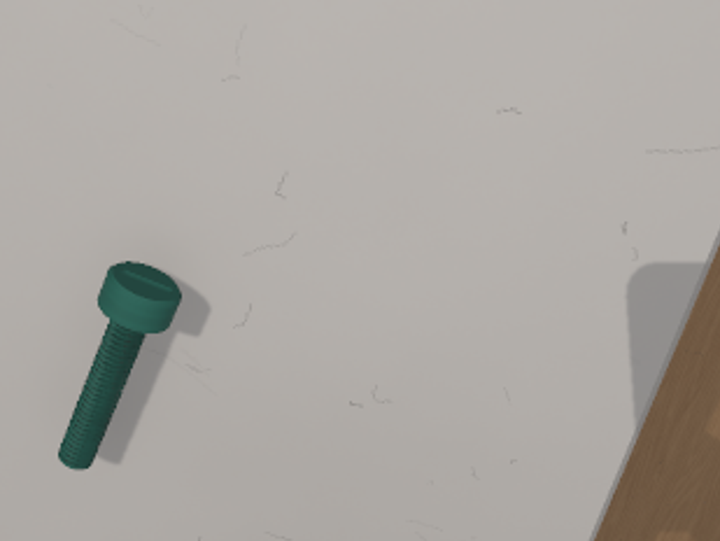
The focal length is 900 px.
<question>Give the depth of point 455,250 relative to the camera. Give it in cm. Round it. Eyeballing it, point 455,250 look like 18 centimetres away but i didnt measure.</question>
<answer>14</answer>
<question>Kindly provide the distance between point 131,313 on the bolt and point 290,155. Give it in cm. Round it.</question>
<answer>3</answer>
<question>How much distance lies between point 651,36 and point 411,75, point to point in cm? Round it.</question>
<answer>3</answer>
